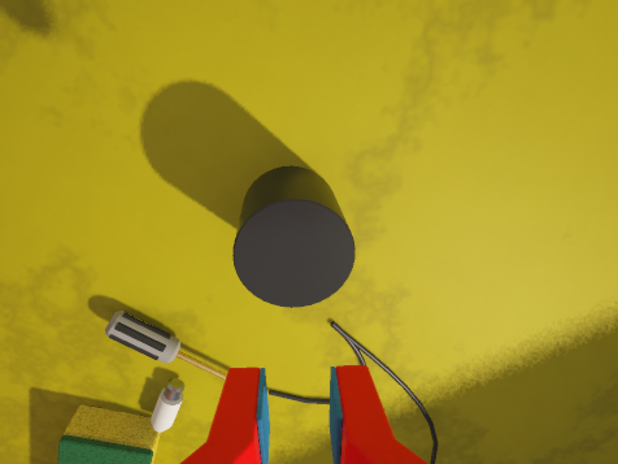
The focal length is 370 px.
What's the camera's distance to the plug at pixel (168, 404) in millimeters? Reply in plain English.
The range from the camera to the plug at pixel (168, 404) is 266 mm.

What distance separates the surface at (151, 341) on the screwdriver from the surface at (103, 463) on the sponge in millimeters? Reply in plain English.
Taking depth into account, the surface at (151, 341) on the screwdriver and the surface at (103, 463) on the sponge are 117 mm apart.

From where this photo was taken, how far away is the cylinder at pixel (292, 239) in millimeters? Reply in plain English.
Along the camera's viewing axis, the cylinder at pixel (292, 239) is 173 mm out.

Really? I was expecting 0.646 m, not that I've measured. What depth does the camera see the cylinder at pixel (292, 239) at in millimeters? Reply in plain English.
The z-distance from the camera to the cylinder at pixel (292, 239) is 173 mm.

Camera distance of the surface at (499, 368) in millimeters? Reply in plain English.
The depth of the surface at (499, 368) is 300 mm.

